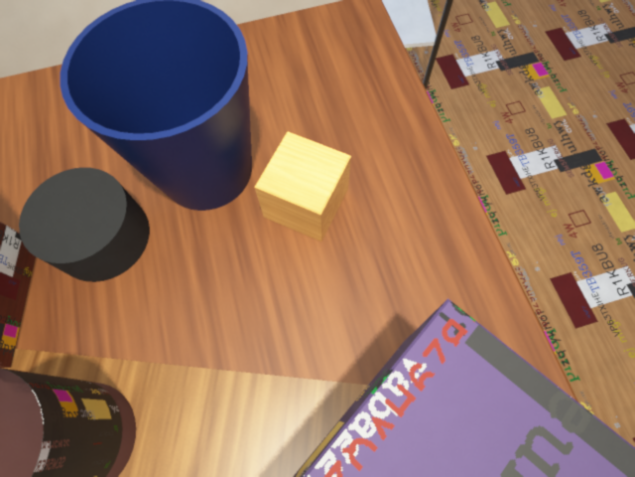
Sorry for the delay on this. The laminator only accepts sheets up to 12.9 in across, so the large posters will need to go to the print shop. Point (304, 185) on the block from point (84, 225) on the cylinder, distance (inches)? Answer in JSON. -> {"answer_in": 4.3}
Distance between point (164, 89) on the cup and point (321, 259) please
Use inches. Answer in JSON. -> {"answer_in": 4.8}
